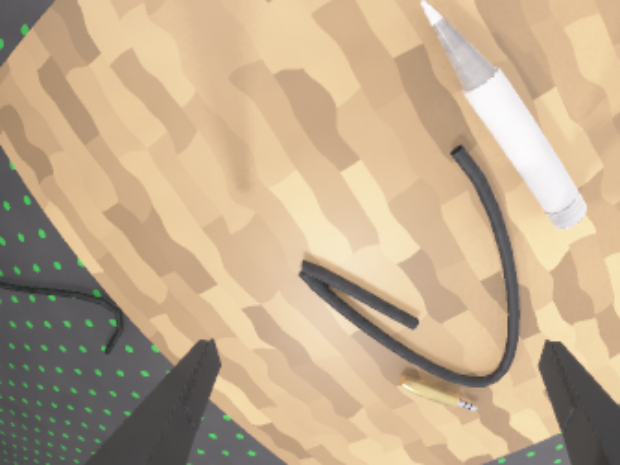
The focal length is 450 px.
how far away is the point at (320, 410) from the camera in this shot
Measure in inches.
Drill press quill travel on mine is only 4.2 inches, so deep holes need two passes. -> Estimated at 9.3 inches.
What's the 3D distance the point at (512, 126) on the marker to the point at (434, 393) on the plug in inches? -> roughly 5.4 inches
